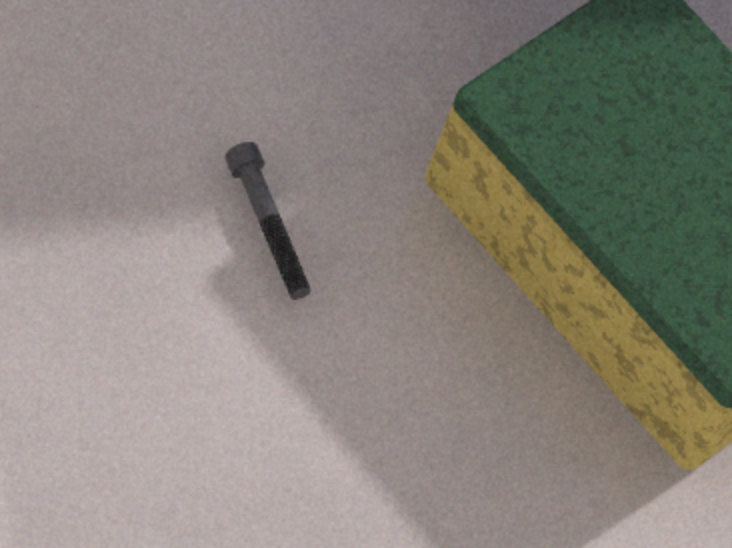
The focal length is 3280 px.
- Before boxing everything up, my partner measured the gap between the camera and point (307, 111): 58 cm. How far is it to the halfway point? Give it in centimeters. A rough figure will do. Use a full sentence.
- That would be 29 cm.
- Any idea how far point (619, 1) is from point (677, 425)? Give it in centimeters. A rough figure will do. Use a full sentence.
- From point (619, 1) to point (677, 425) it is 7 cm.
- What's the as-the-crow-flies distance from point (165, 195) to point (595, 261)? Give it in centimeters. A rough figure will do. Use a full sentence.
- The segment joining point (165, 195) and point (595, 261) has a length of 8 cm.
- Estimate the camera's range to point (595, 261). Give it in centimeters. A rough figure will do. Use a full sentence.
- The distance from the camera to point (595, 261) is 54 cm.
